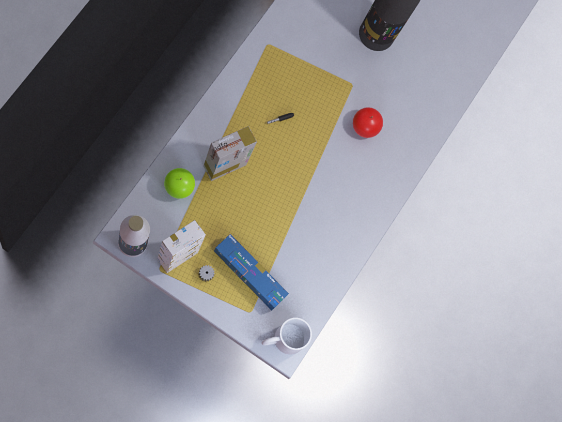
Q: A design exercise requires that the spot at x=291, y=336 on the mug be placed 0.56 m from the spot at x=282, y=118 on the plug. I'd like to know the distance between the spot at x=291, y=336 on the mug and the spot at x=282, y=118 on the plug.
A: 0.5 m
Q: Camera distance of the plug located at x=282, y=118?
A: 2.57 m
